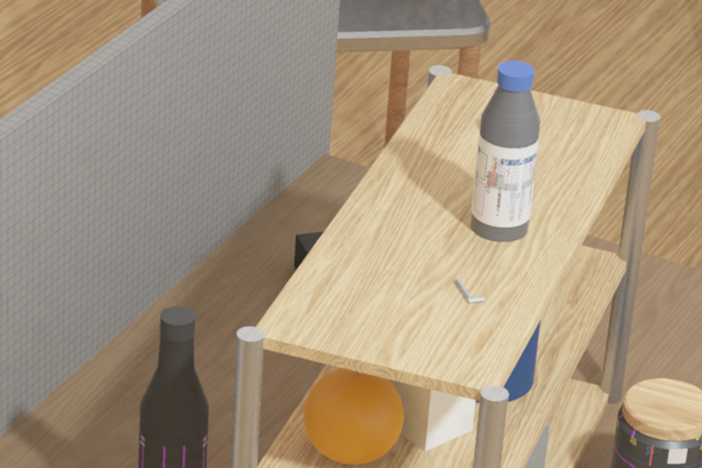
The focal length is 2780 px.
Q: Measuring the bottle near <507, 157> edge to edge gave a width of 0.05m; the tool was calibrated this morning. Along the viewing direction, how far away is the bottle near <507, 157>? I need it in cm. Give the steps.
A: Real span ≈ 5.0 cm (your figure)
Edges: (478, 148), (536, 154)
Span in pixels = √((536 − 478)² + (154 − 148)²) = 58 px
Depth = focal length × real span / span in pixels = 2780 × 5.0 / 58 = 239.7 cm
